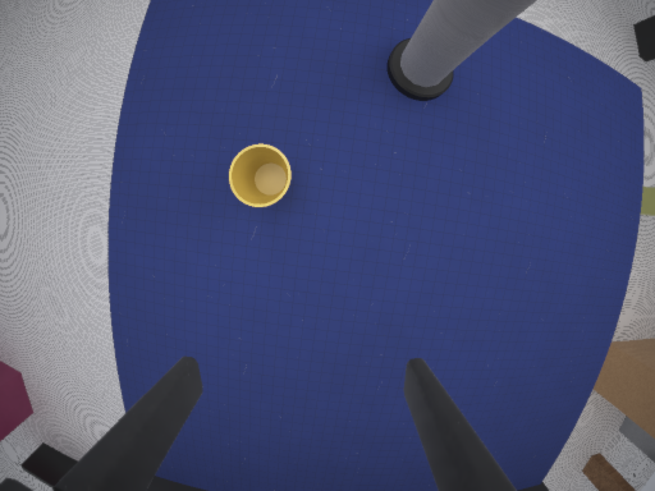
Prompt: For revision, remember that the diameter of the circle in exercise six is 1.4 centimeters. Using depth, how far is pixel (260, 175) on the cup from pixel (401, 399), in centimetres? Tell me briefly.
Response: It's about 39 centimetres.

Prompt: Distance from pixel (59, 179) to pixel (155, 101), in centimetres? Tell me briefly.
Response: Around 127.1 centimetres.

